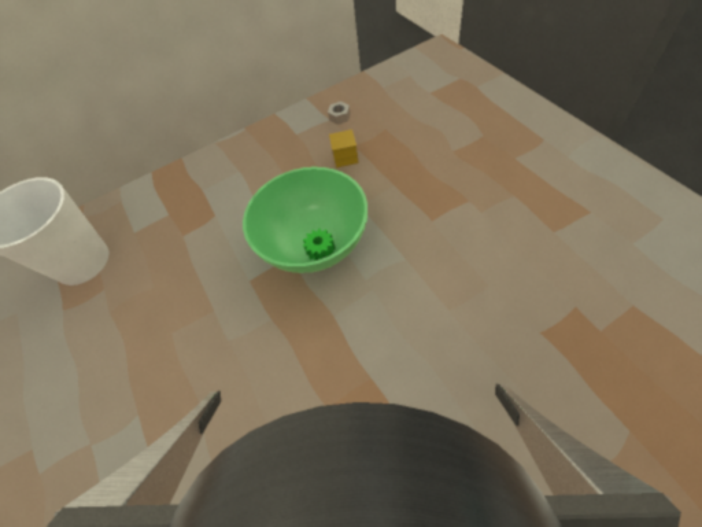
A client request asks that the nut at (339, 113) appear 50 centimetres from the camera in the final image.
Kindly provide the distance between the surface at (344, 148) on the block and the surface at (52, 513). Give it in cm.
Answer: 42.5 cm
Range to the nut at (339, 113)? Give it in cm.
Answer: 51.9 cm
